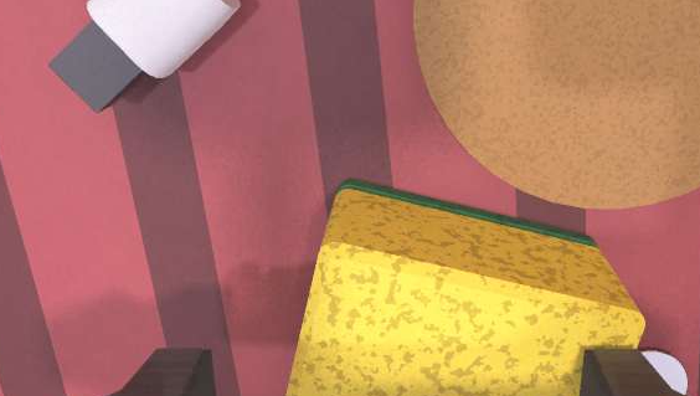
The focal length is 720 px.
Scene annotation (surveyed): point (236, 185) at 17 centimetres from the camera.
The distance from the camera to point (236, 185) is 17 centimetres.
